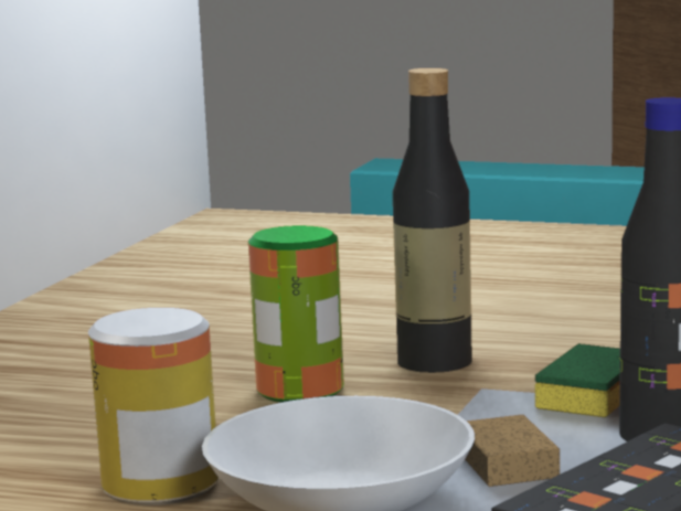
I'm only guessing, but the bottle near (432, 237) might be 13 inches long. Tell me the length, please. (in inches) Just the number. 9
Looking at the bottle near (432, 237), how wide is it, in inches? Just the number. 2
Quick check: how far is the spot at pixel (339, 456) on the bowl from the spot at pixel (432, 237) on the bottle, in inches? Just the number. 9
